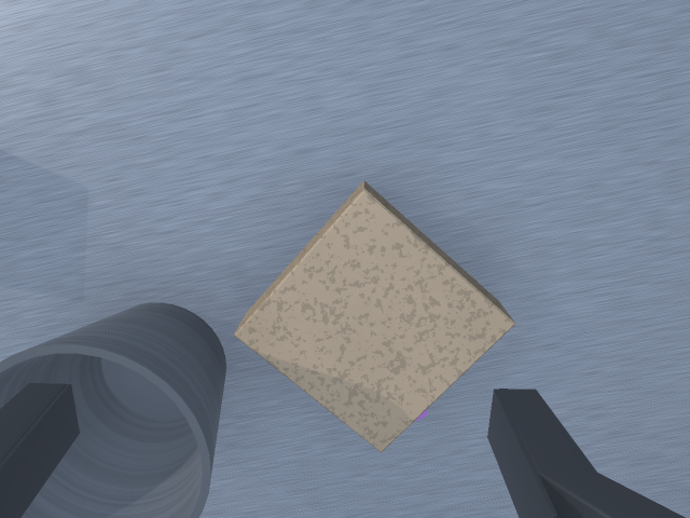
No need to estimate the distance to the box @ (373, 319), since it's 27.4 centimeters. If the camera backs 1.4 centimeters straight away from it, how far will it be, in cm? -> 28.8
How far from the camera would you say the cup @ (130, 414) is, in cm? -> 32.2
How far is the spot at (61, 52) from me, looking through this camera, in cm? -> 27.9
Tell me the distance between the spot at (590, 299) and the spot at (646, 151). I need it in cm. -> 8.4
